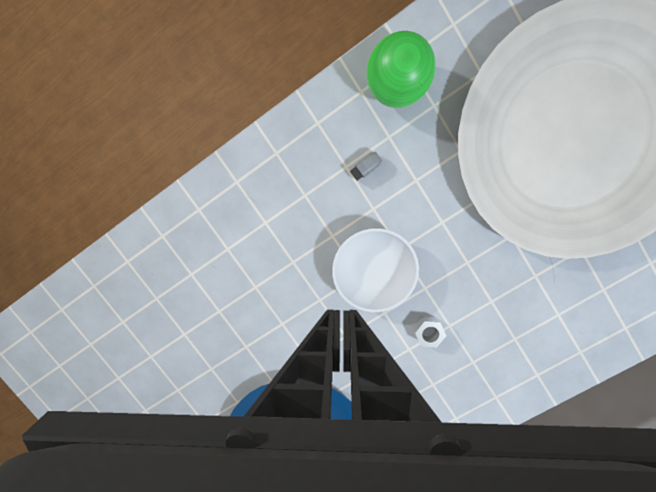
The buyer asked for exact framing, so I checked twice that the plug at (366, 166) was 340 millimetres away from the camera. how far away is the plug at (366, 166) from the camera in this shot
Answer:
340 millimetres
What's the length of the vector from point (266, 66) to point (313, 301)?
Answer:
1041 millimetres
